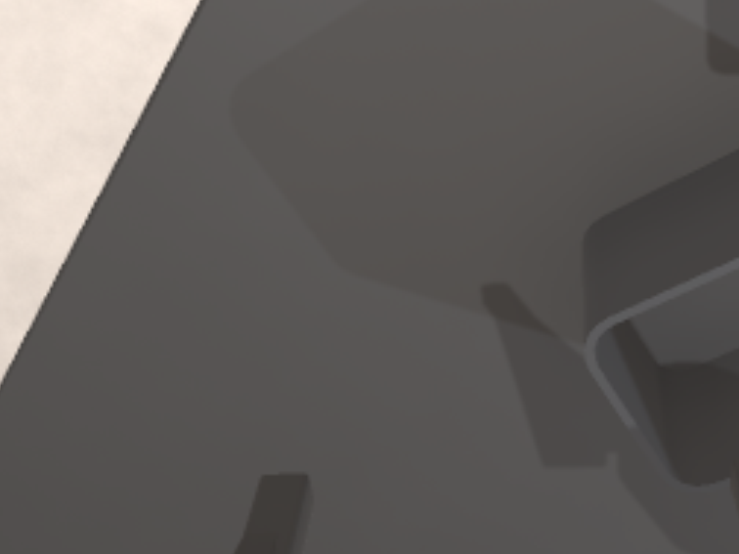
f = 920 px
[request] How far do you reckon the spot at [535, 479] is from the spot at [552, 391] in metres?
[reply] 0.041
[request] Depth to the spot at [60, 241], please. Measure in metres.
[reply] 1.135
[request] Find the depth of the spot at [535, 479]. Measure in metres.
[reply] 0.34
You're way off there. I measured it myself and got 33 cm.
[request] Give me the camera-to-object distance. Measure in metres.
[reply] 0.33
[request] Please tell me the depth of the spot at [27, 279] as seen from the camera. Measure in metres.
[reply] 1.138
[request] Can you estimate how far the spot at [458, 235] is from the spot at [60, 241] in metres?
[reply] 0.897
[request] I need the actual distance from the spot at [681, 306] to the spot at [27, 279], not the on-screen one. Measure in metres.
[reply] 0.987
